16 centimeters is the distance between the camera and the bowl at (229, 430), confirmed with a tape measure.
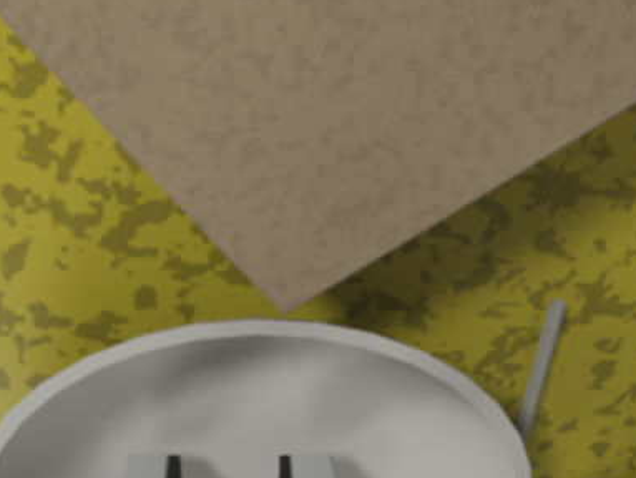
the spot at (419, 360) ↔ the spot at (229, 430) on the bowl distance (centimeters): 5.1
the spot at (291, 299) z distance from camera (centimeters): 11.5
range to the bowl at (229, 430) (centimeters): 16
